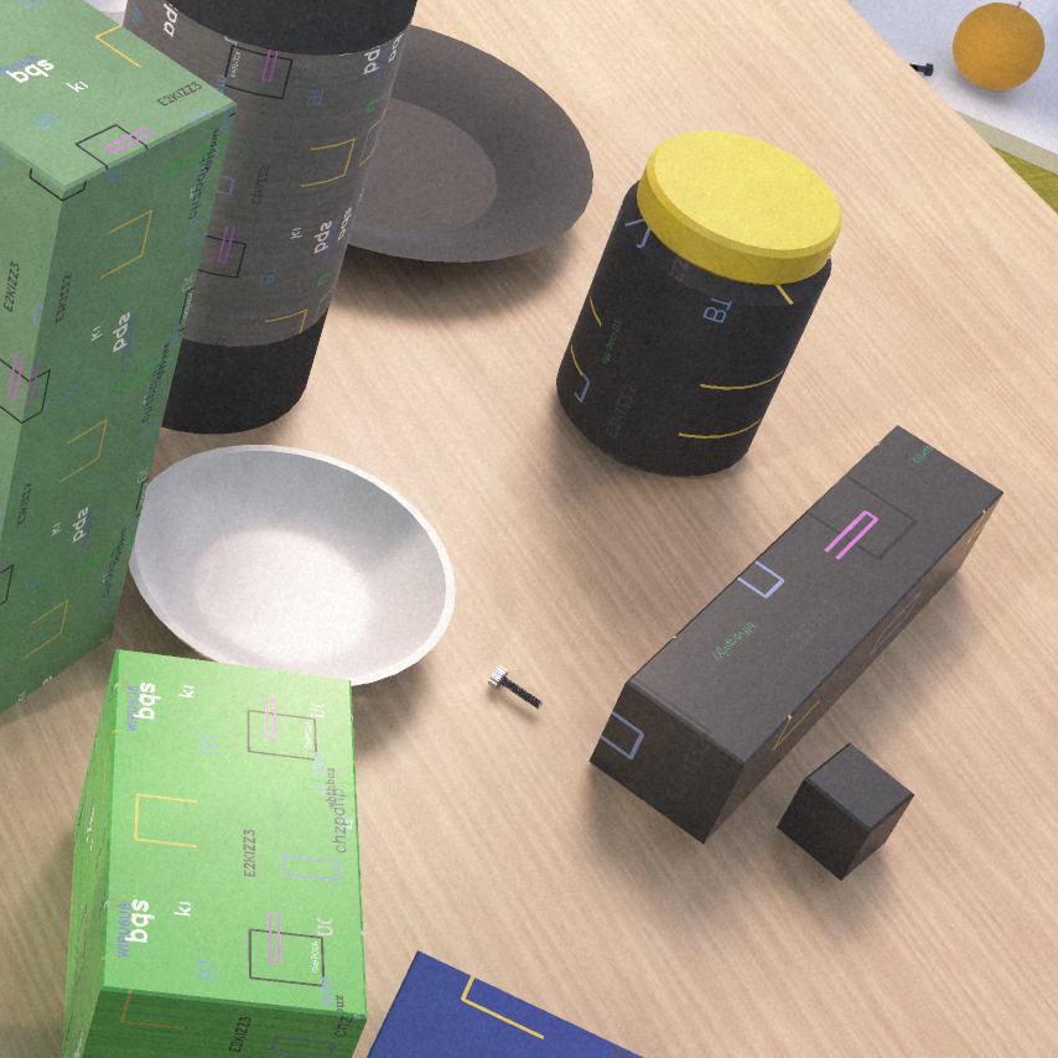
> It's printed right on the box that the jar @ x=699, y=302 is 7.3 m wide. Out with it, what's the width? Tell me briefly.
That 7.3 m doesn't fit this picture. I'd estimate 7.3 centimetres.
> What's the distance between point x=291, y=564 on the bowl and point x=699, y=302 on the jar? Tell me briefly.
16.2 centimetres or so.
